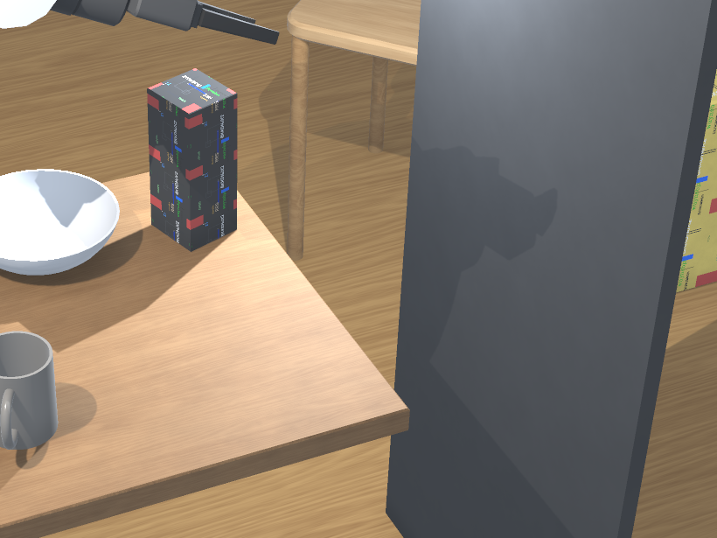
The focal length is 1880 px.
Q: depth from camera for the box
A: ~2 m
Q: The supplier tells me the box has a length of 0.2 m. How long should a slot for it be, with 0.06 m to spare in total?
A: 0.26 m
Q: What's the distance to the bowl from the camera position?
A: ~2.14 m
